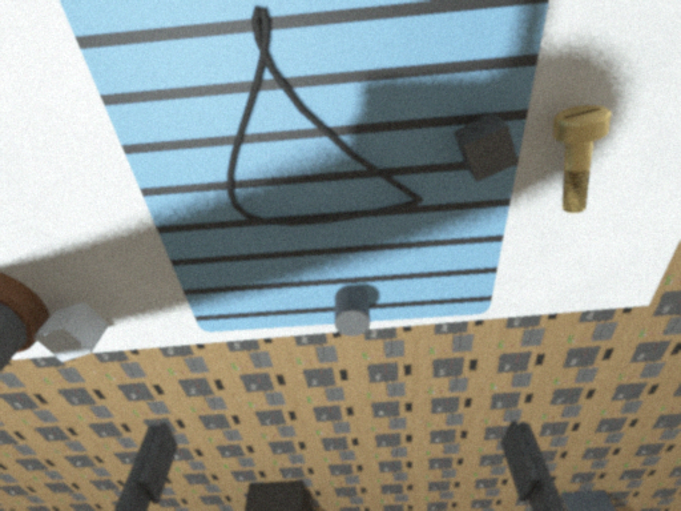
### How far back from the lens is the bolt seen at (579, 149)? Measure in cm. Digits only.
24.7

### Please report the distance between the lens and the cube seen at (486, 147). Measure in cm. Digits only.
23.9

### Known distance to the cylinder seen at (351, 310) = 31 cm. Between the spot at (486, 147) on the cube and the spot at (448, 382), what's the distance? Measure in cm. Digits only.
157.5

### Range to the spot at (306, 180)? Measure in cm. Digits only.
27.8

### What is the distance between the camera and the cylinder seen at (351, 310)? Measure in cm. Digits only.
31

